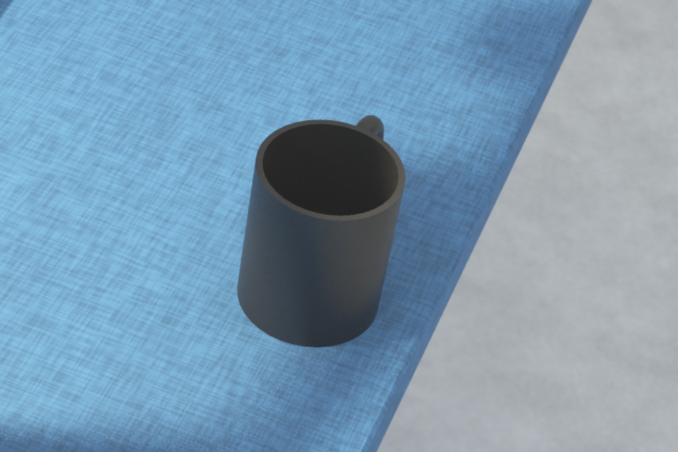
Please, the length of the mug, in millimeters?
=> 101 mm
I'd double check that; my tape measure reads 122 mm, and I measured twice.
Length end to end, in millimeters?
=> 122 mm
